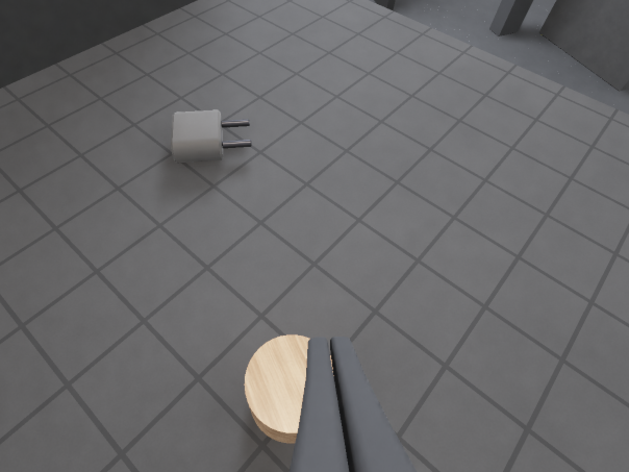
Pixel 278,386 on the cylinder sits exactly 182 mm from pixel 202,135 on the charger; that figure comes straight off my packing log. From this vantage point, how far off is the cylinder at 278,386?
About 172 mm
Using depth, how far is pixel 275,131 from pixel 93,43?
About 452 mm
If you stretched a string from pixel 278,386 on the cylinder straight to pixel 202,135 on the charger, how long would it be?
182 mm
